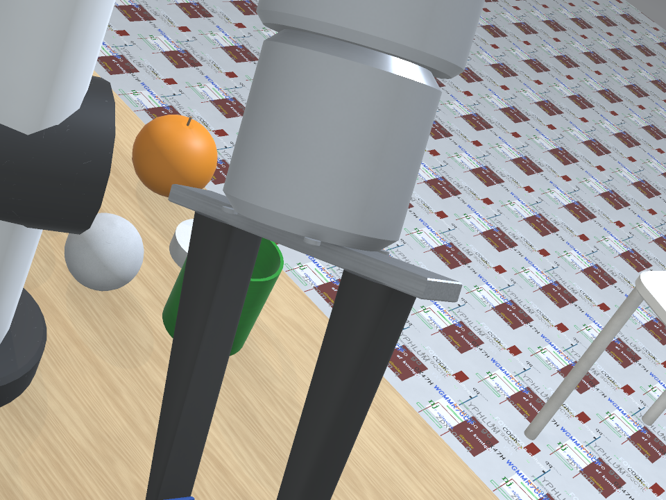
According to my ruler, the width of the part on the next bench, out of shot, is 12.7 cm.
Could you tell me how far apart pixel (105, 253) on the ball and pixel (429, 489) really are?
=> 33.7 cm
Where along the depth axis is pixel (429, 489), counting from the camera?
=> 93.7 cm
